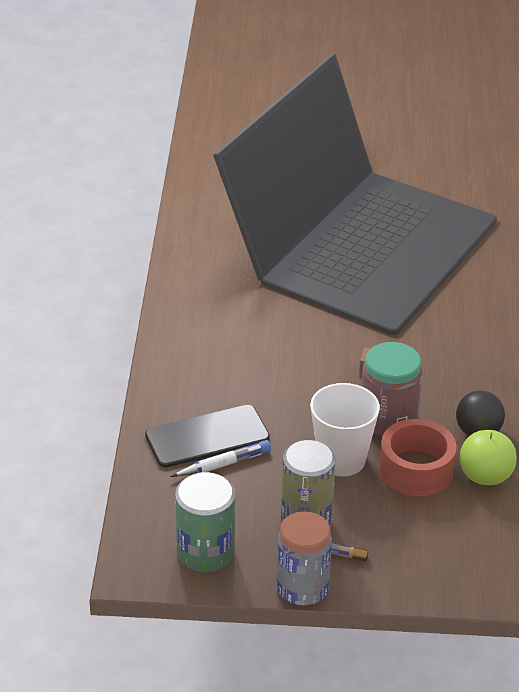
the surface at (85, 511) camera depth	3.19 metres
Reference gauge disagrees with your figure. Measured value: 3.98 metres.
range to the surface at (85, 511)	3.98 metres
